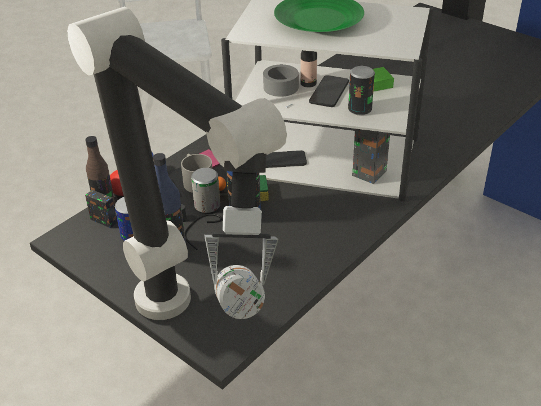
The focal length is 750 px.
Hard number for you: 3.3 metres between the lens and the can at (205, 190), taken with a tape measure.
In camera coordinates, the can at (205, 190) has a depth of 3.3 metres.
